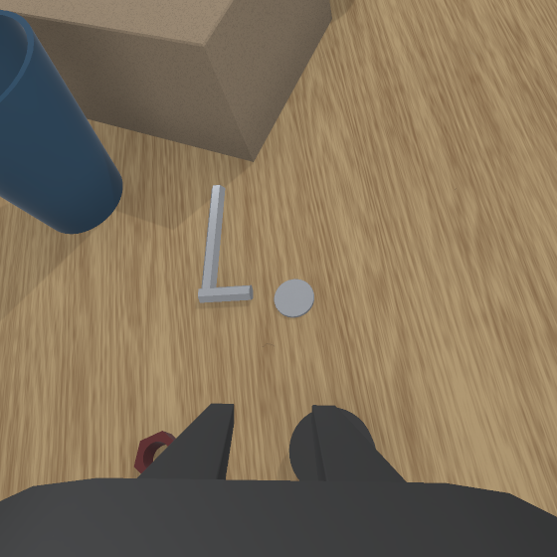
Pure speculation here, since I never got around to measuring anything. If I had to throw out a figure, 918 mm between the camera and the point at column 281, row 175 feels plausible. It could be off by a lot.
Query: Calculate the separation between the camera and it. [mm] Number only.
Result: 287
